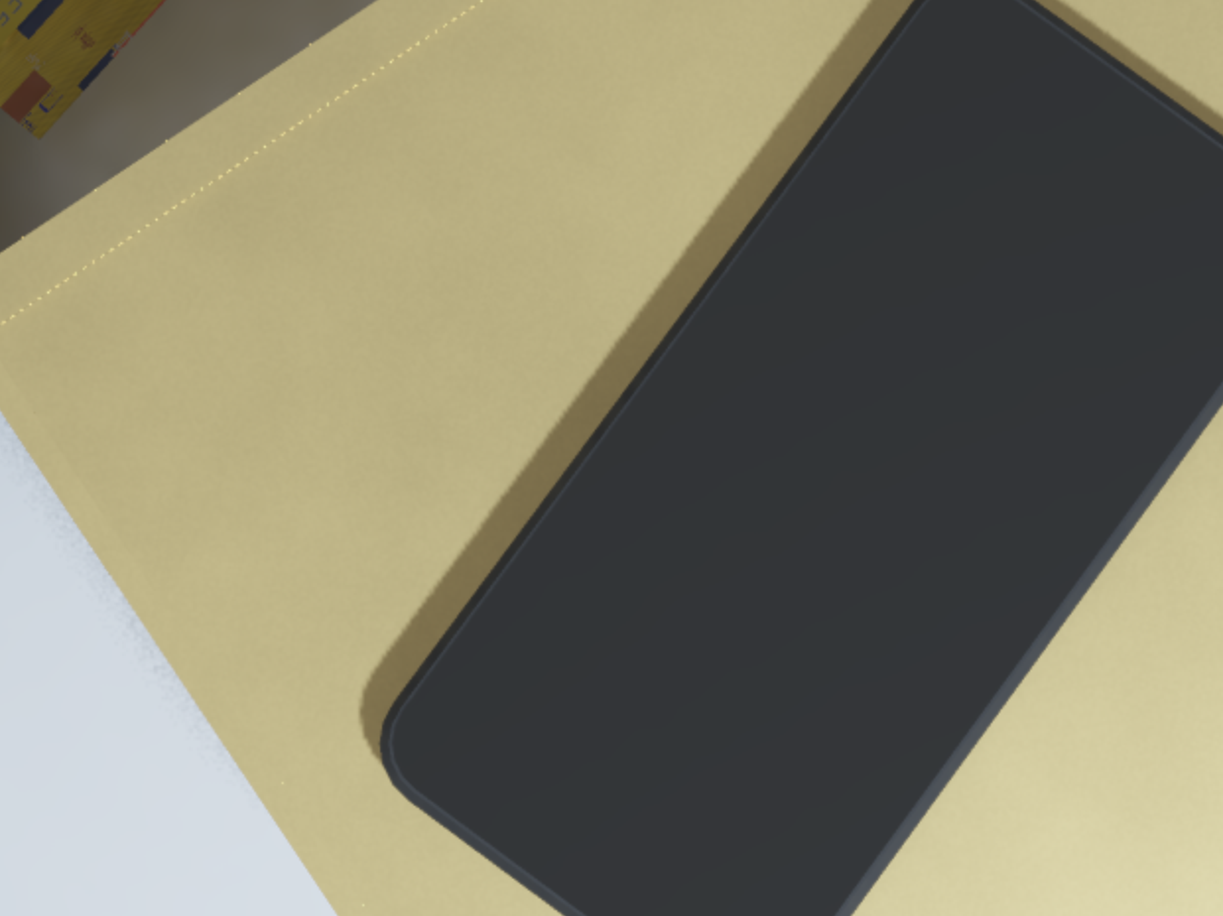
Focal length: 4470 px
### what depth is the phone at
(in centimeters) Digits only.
63.9

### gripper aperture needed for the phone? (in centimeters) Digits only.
7

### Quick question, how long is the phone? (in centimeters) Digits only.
14.5

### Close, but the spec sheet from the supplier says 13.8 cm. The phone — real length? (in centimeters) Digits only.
13.8

